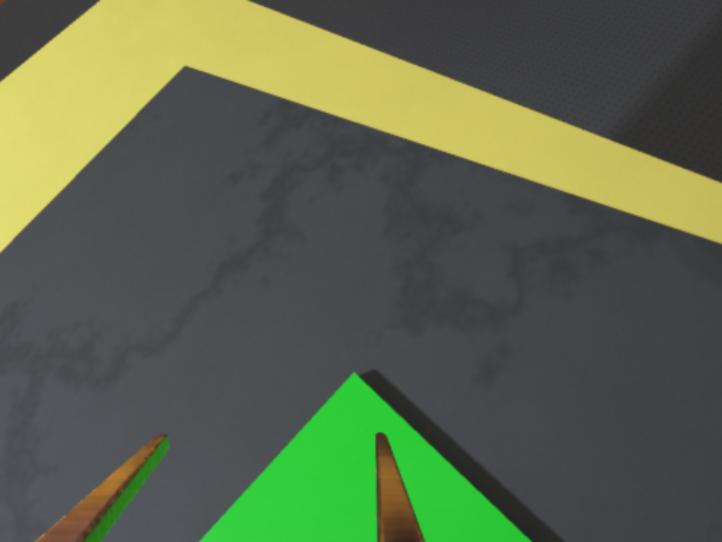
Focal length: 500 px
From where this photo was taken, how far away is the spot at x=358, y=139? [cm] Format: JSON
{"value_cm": 27.2}
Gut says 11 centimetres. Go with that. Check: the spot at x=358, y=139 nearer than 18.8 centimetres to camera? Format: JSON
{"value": false}
